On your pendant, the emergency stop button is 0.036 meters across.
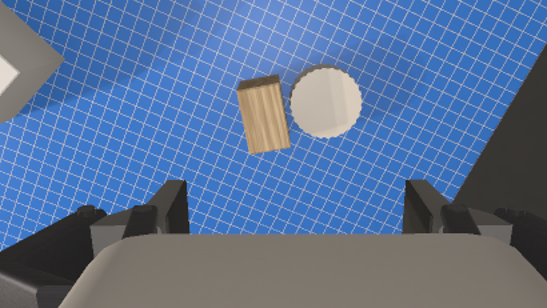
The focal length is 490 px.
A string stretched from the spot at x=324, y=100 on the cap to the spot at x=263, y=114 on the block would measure 0.049 meters.
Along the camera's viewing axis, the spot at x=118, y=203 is 0.406 meters out.
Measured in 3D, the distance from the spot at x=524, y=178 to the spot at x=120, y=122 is 1.303 meters.
